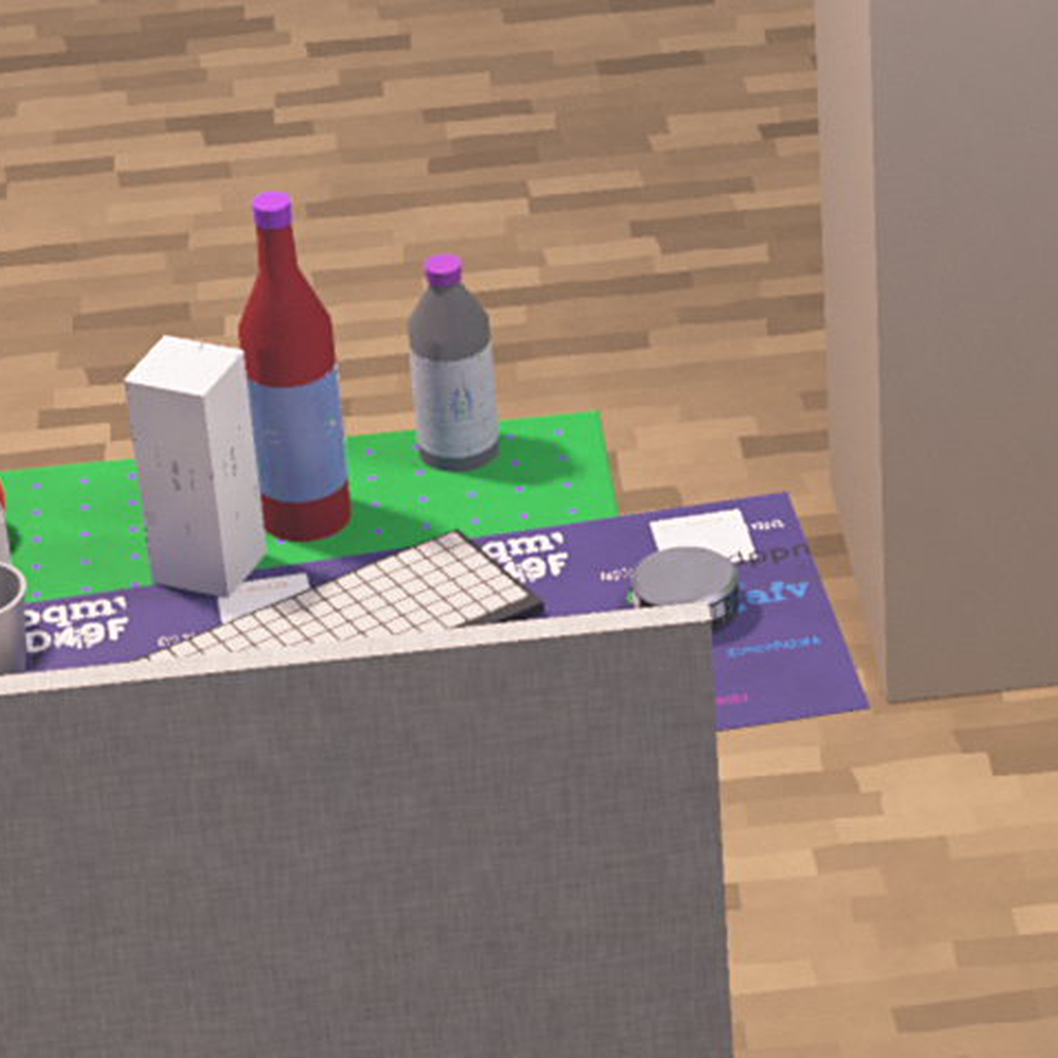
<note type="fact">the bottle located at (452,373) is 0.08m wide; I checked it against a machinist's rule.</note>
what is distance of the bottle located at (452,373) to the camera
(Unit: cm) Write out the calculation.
Physical size ≈ 8.0 cm (given)
Edges: (410, 366), (489, 359)
Size in the image = √((489 - 410)² + (366 - 359)²) = 79 px
Focal length ≈ 4570 px
Depth = focal length × physical size / size in the image = 4570 × 8.0 / 79 = 462.8 cm
